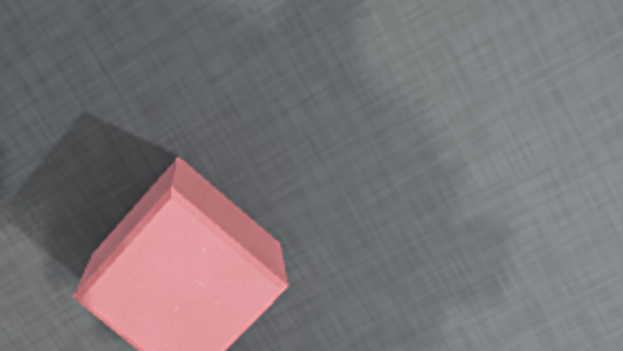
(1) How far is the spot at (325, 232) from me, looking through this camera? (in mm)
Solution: 201 mm.
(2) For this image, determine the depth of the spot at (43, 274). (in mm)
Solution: 196 mm.
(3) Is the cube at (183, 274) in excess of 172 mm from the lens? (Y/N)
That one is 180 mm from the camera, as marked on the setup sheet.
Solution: Y.
